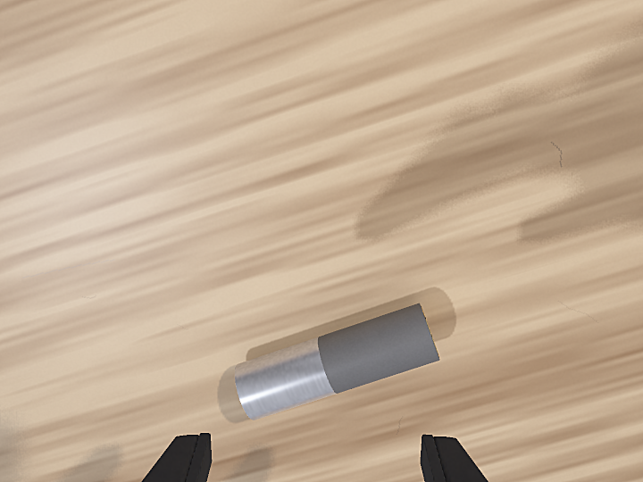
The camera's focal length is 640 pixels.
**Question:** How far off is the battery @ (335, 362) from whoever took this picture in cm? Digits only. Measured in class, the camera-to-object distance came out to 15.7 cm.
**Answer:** 15.7

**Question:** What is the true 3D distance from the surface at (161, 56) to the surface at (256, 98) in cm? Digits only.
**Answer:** 2.4

